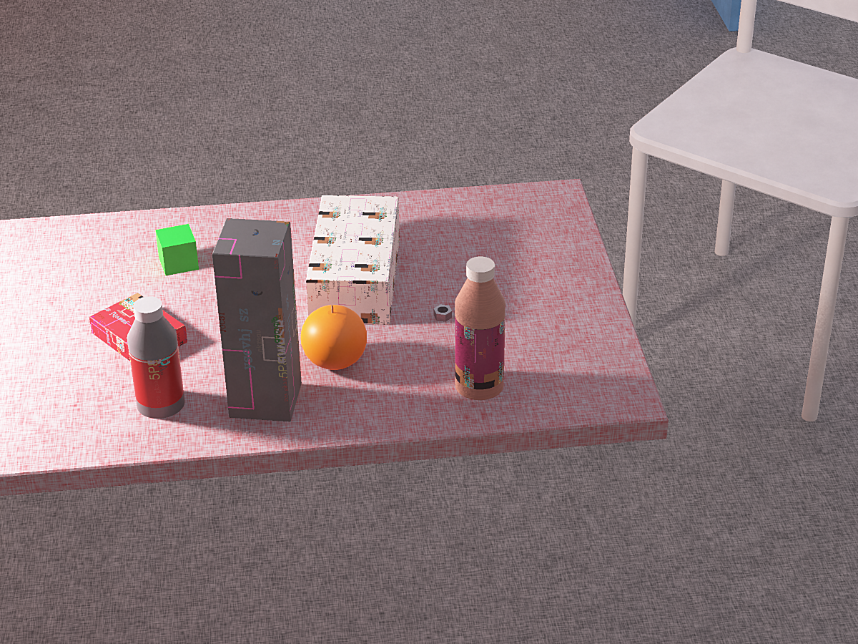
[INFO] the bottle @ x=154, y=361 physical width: 0.05 m
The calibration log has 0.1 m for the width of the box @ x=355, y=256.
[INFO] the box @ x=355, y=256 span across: 0.1 m
